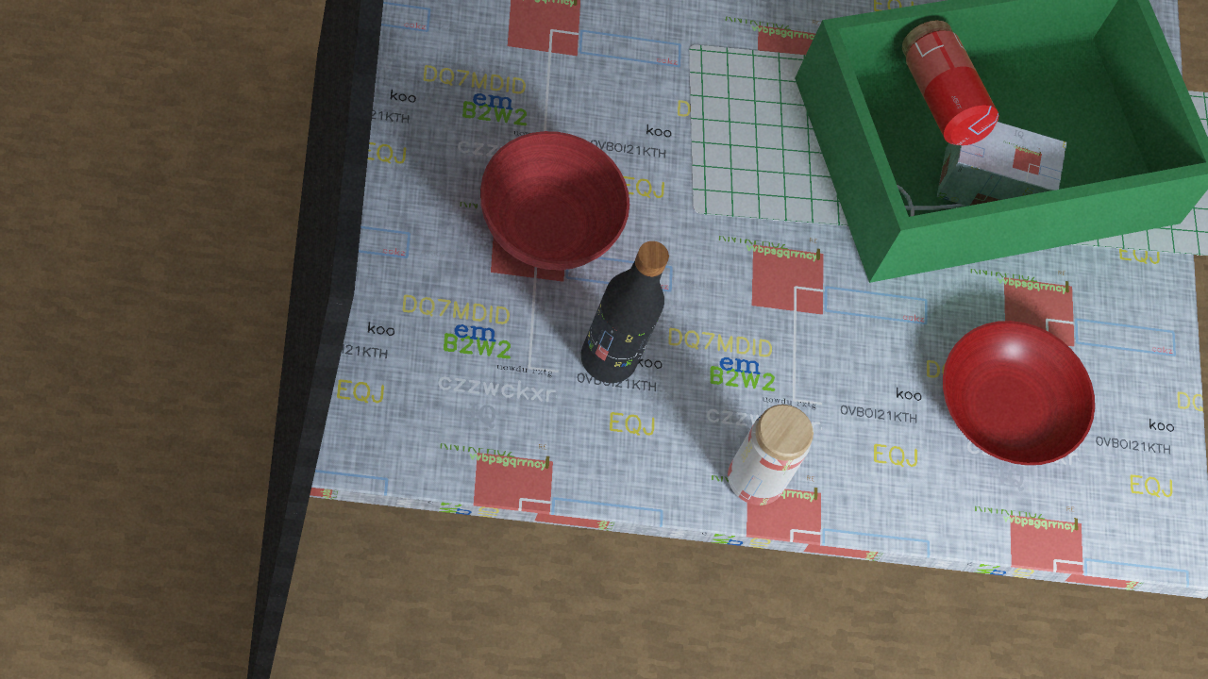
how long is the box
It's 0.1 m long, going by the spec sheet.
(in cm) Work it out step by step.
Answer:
Actual size = 10.0 cm (as stated)
Answer: 10.0 cm
